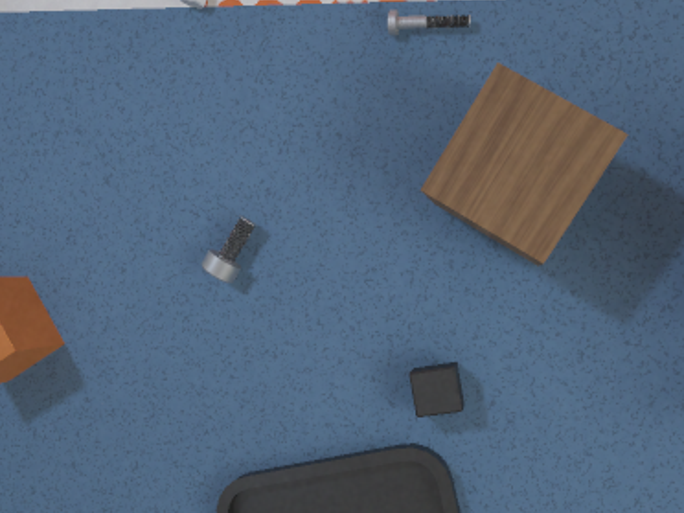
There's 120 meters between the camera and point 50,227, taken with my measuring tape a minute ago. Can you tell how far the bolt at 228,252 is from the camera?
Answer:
0.384 meters
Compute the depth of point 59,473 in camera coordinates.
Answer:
0.416 meters
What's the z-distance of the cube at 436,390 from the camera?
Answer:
0.349 meters
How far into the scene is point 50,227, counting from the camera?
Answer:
About 0.421 meters, going by the photo. Is 120 meters a typo?
